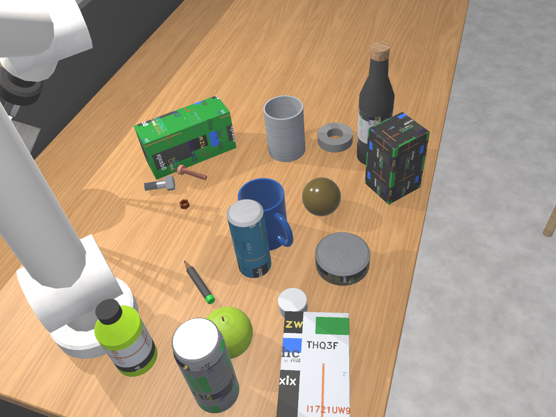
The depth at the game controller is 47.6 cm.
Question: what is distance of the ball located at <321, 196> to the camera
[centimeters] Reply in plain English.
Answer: Roughly 84.4 cm.

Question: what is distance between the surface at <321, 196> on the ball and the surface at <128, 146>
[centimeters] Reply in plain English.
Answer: It comes to 45.5 cm.

